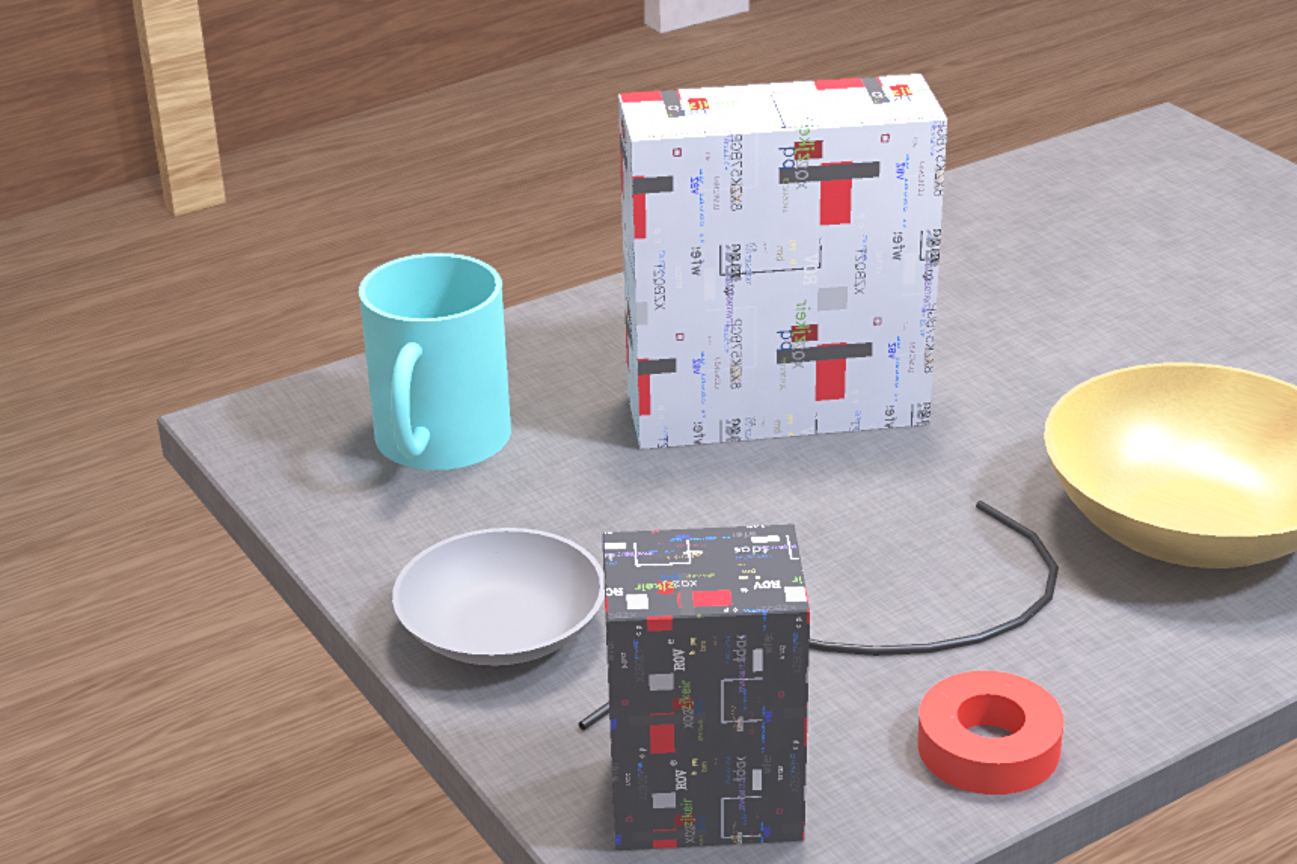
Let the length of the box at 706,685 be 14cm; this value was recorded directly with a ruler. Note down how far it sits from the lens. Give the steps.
Actual span ≈ 14.0 cm (your figure)
Opposite edges: (703, 527), (716, 845)
Span in the image = √((716 - 703)² + (845 - 527)²) = 318 px
Focal length ≈ 2180 px
Depth = focal length × actual span / span in the image = 2180 × 14.0 / 318 = 96.0 cm
